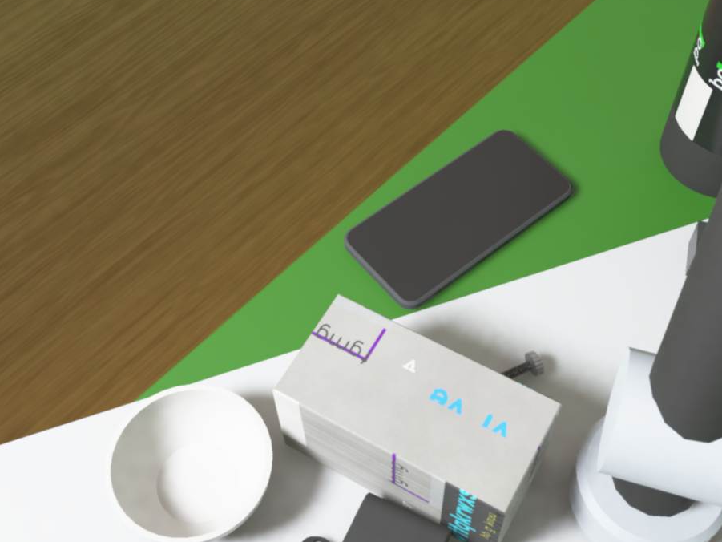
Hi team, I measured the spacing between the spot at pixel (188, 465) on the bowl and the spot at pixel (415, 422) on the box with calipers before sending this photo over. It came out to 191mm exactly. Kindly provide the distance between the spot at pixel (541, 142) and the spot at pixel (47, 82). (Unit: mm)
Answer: 586mm
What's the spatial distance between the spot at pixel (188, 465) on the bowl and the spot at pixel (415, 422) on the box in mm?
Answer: 191mm
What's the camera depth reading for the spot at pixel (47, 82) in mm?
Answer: 1144mm
